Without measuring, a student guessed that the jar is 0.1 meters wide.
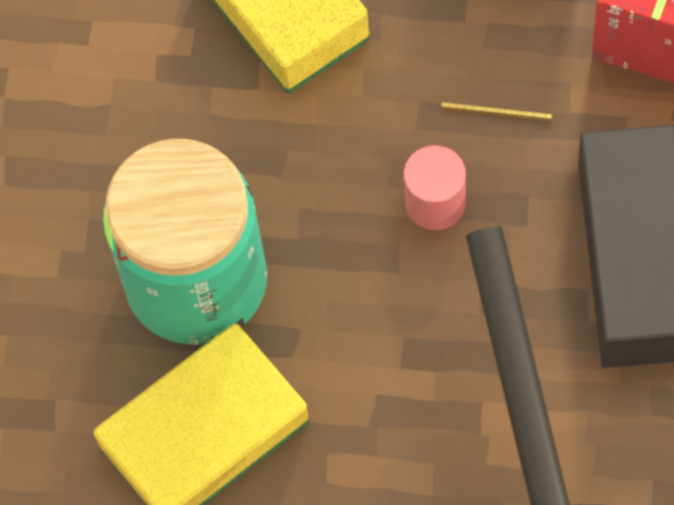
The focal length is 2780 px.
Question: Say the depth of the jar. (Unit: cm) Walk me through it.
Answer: Actual span ≈ 8.5 cm
Edge pixels: (116, 264), (256, 217)
Span in pixels = sqrt((256 - 116)^2 + (264 - 217)^2) = 148 px
Depth = focal length * actual span / span in pixels = 2780 * 8.5 / 148 = 159.7 cm
